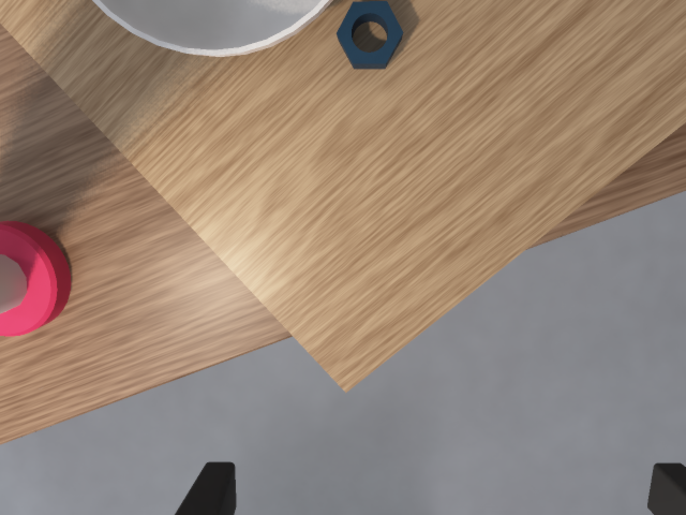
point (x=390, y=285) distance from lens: 0.374 m
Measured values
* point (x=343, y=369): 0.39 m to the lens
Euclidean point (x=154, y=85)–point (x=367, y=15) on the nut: 0.161 m
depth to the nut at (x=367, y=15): 0.322 m
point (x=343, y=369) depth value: 0.39 m
